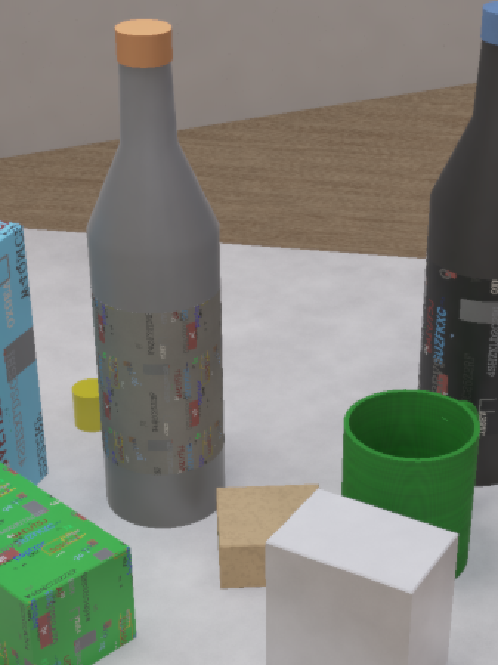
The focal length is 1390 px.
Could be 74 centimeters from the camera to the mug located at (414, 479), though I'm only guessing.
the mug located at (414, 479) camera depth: 76.7 centimeters
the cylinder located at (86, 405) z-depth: 95.4 centimeters
